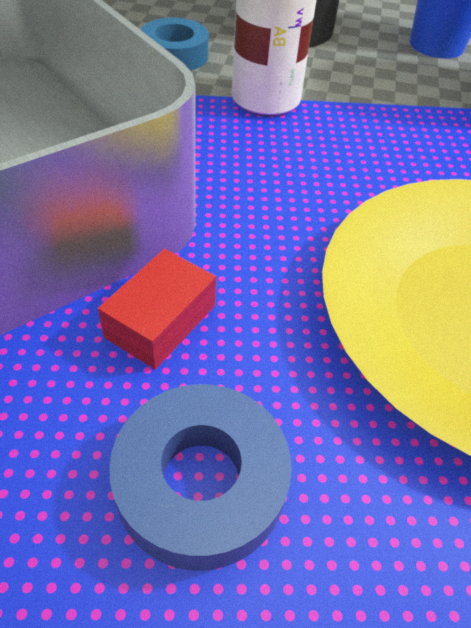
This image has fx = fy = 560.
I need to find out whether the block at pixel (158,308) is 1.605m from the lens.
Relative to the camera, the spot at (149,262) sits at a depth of 0.284m.
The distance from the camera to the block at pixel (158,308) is 0.266m.
